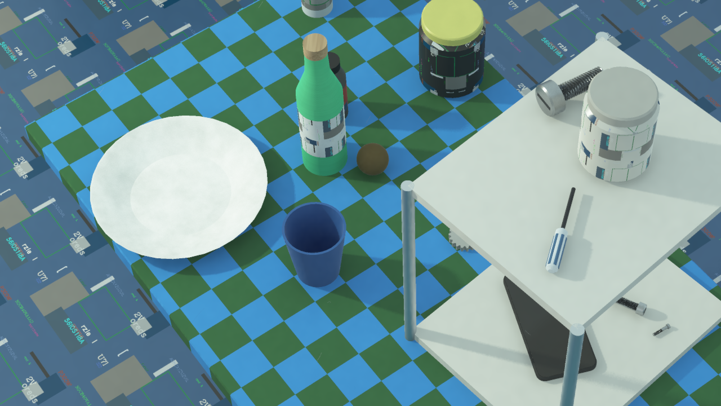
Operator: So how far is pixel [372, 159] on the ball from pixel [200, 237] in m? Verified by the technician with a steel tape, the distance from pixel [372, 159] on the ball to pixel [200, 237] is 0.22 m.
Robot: 0.22 m
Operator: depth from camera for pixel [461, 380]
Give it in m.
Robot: About 1.71 m
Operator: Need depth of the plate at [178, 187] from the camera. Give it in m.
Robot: About 1.88 m
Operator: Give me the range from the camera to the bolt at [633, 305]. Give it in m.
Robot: About 1.74 m
